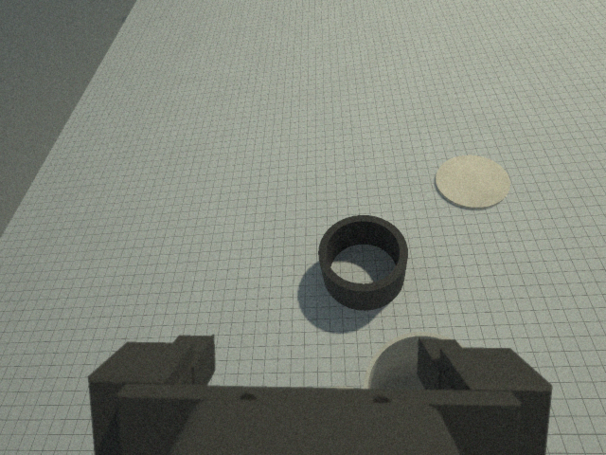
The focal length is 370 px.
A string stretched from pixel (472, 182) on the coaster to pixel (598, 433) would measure 28.2 cm.
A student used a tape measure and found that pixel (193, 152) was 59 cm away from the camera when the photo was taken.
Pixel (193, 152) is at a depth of 59 cm.
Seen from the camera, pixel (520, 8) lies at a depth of 68.4 cm.
